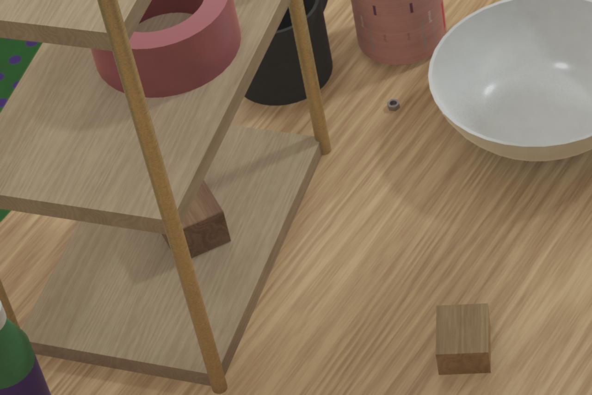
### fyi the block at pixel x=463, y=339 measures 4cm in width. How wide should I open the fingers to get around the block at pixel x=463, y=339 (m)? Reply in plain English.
You said it's 0.04 meters.

